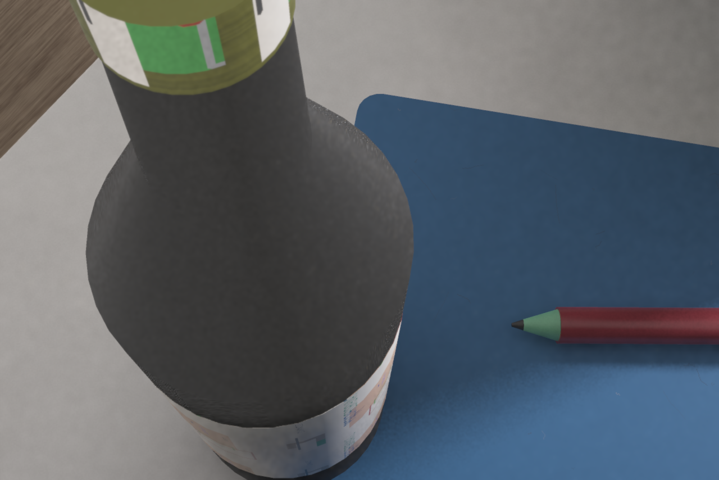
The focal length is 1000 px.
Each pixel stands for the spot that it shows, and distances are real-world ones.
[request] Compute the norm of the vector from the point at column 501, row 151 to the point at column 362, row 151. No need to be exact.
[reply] roughly 9in
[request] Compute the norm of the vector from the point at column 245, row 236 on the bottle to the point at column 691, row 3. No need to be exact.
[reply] That's roughly 14in.
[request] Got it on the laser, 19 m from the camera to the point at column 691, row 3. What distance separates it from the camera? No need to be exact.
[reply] 19 m can't be right. It looks like about 19in.
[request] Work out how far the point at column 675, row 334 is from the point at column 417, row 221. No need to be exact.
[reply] I'd say 5in.
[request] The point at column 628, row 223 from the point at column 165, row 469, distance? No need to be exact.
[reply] Roughly 9in in a straight line.
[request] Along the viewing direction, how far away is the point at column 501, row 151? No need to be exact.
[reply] I'd estimate 17in.
